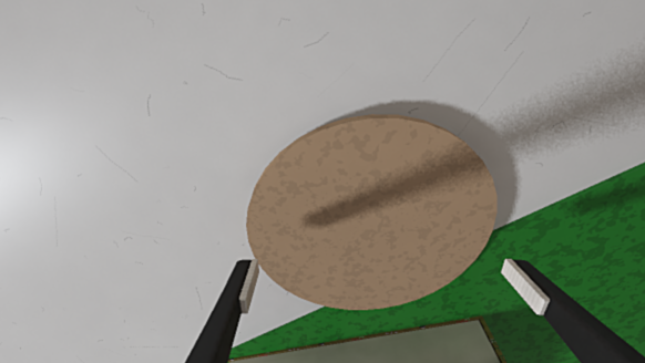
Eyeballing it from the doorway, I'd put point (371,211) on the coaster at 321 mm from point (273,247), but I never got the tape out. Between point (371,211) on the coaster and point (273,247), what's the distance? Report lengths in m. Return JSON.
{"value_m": 0.046}
